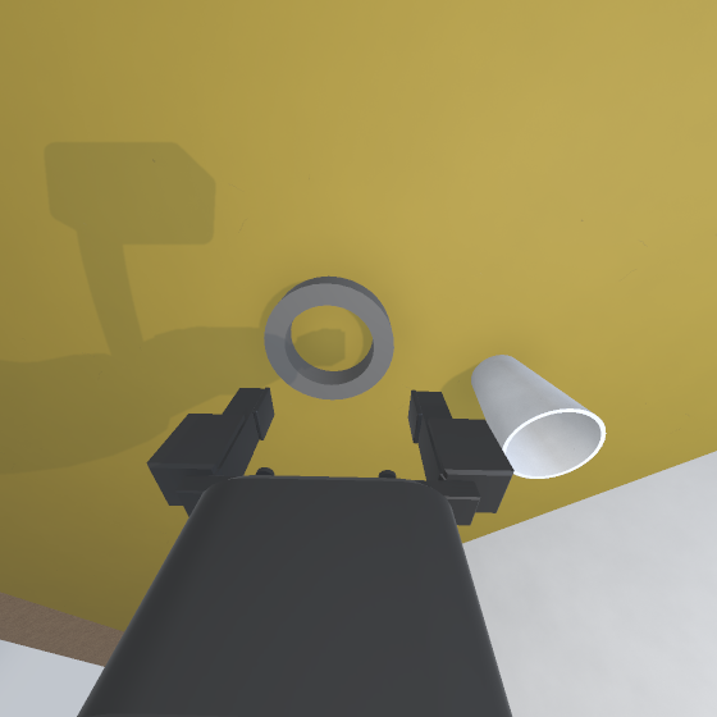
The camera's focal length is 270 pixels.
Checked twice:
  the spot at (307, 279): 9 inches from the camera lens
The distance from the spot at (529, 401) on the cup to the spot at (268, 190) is 9.5 inches.
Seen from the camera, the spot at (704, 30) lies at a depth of 6.2 inches.
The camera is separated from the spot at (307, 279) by 9 inches.
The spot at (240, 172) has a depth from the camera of 7.6 inches.
